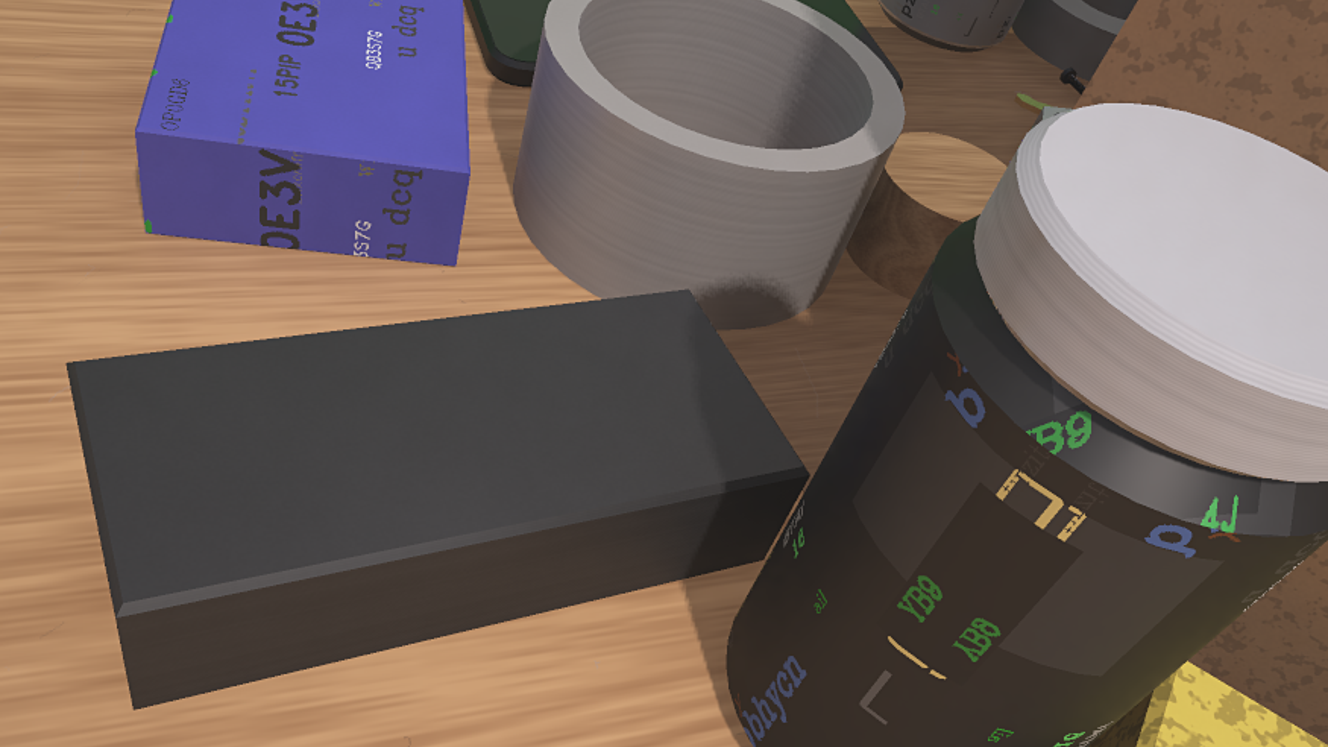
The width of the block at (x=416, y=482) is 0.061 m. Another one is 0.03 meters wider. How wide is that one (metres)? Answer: 0.091 meters.
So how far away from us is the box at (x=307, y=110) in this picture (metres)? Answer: 0.262 meters.
